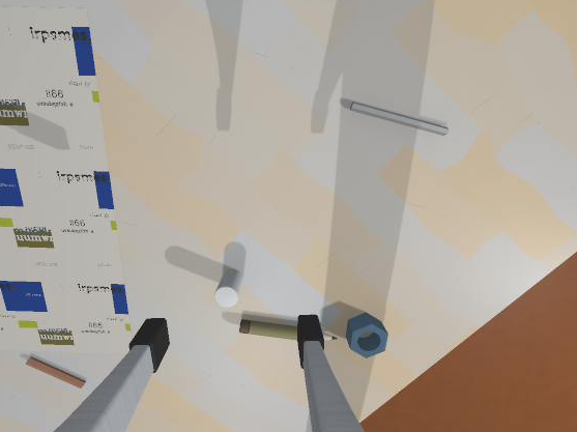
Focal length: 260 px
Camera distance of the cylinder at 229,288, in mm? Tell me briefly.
It's roughly 205 mm from the lens.

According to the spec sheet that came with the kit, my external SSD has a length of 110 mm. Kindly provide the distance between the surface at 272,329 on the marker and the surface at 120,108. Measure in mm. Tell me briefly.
227 mm or so.

